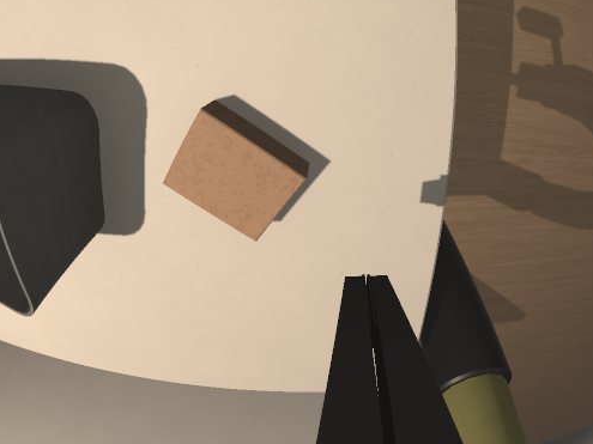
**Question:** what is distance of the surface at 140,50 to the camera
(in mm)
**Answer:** 143 mm.

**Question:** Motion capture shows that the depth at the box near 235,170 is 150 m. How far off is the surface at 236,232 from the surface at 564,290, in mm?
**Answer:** 1795 mm.

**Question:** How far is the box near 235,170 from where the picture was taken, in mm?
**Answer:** I think there's been a mix-up: it looks like 154 mm, not 150 m.

